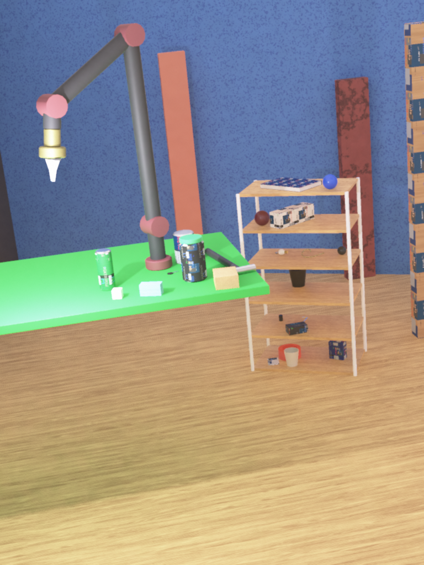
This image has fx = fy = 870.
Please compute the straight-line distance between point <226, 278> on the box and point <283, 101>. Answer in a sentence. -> The straight-line distance between point <226, 278> on the box and point <283, 101> is 2.86 metres.
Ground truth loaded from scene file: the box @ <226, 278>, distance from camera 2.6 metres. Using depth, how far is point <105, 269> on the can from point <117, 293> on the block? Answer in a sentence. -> As the crow flies, point <105, 269> on the can to point <117, 293> on the block is 0.11 metres.
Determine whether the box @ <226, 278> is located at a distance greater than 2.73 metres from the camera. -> Nope.
